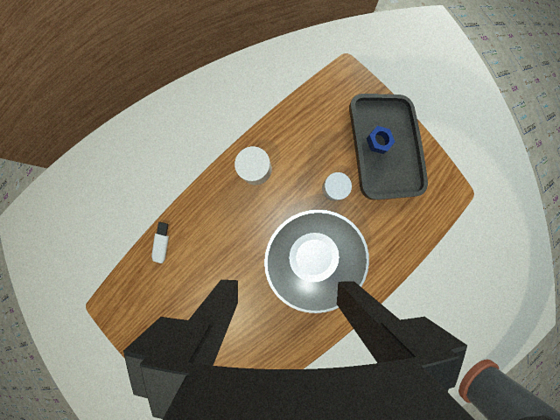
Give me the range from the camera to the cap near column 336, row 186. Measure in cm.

31 centimetres

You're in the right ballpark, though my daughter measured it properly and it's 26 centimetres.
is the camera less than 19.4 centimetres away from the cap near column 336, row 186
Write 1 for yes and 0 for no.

0

